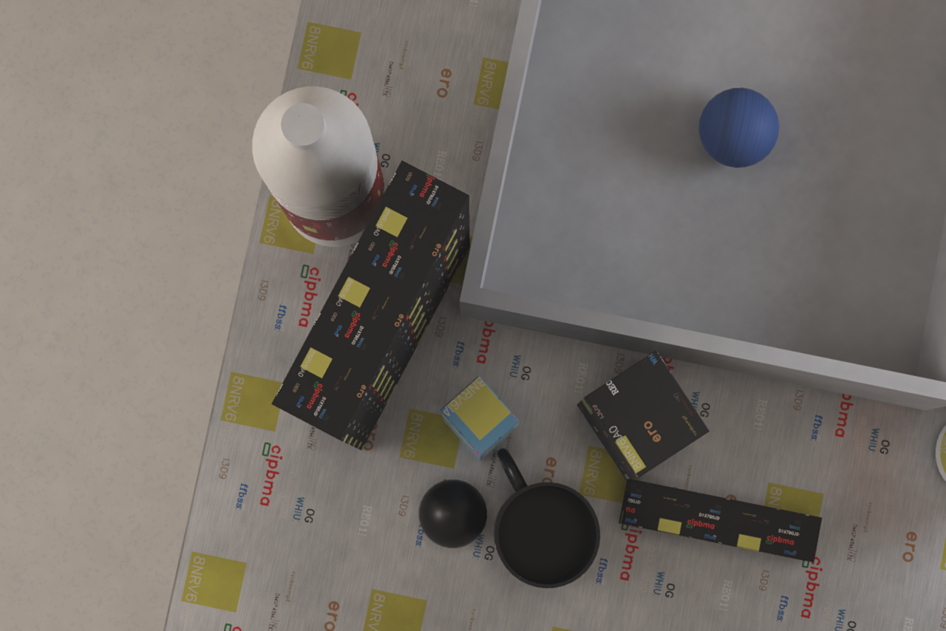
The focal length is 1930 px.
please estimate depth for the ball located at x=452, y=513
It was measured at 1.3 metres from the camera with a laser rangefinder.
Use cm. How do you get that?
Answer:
Depth: about 130.0 cm, as given
No estimate is needed, so the answer is 130.0 cm.
